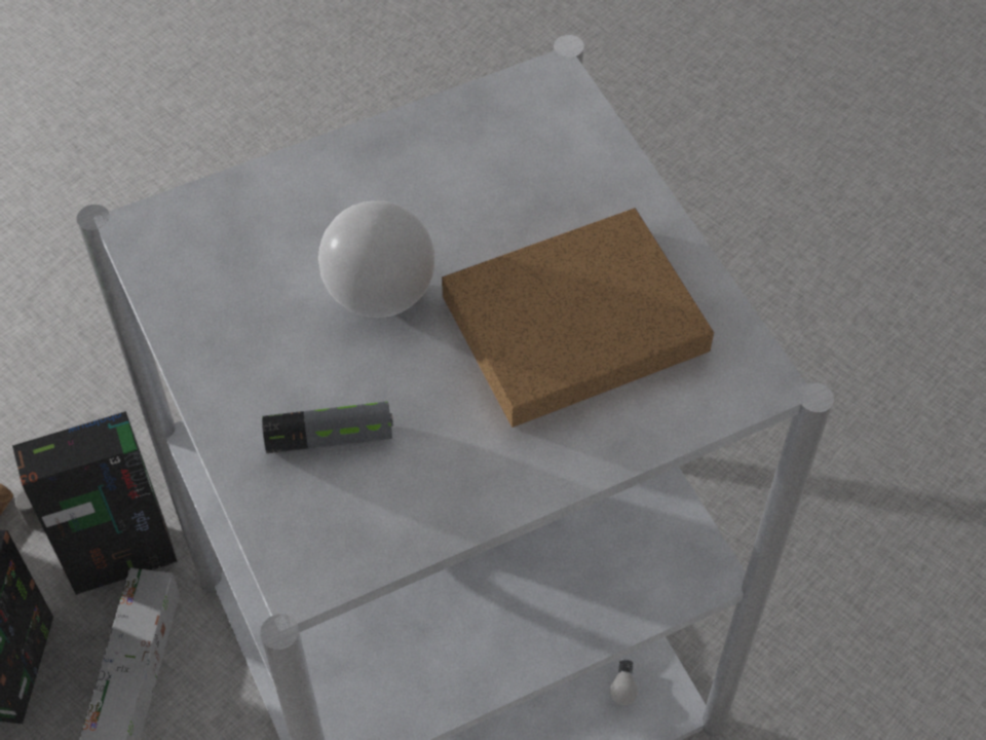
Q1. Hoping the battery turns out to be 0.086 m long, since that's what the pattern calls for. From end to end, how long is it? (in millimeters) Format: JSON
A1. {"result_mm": 70}

